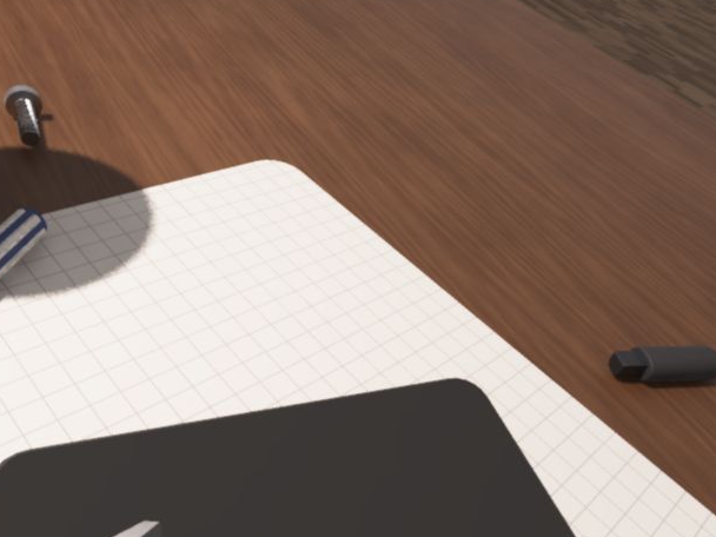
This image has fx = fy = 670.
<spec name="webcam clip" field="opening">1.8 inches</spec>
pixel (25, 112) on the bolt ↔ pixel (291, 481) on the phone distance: 8.3 inches
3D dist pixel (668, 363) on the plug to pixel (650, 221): 5.4 inches
